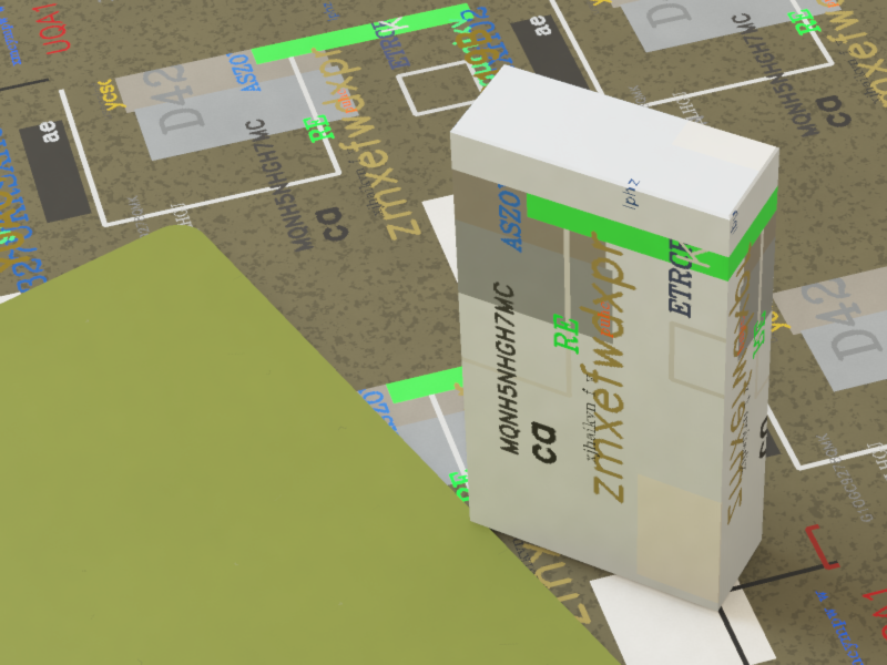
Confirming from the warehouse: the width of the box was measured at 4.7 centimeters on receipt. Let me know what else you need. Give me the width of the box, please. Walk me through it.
Physical size ≈ 4.7 cm (your figure)
So the width is 4.7 cm.
